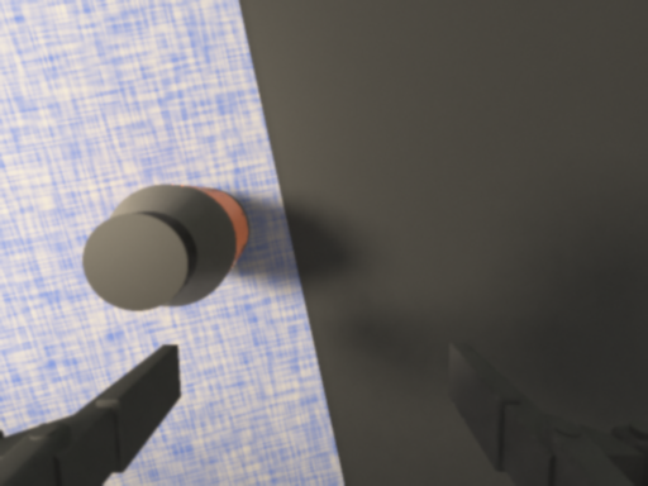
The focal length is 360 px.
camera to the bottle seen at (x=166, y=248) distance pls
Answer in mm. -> The camera is 108 mm from the bottle seen at (x=166, y=248).
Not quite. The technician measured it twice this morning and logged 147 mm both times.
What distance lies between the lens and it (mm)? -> It's 147 mm.
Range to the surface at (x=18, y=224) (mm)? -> 275 mm from the camera.
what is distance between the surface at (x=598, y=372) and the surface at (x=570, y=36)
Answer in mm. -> Straight line: 315 mm.
